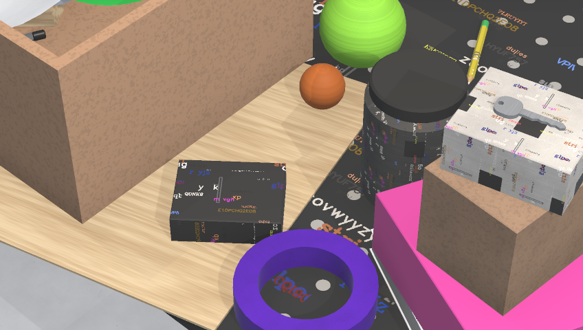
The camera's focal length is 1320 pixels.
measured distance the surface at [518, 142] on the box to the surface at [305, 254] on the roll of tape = 25.7 cm
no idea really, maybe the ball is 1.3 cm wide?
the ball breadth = 4.2 cm
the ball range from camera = 120.1 cm
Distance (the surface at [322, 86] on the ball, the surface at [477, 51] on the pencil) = 18 cm
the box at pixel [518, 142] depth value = 88.4 cm
